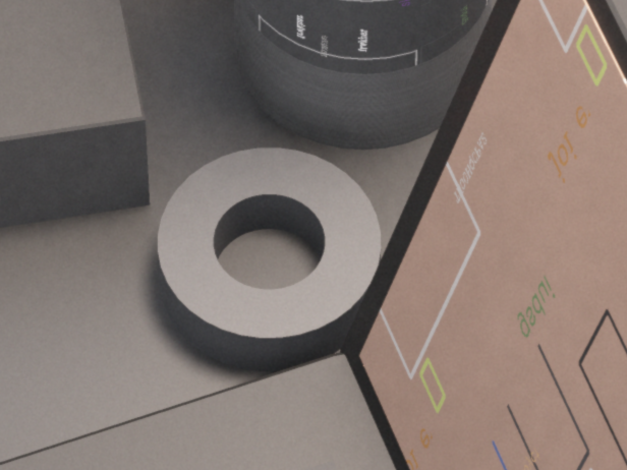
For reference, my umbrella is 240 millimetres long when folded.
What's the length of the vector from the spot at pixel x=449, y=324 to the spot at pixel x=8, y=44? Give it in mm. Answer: 166 millimetres
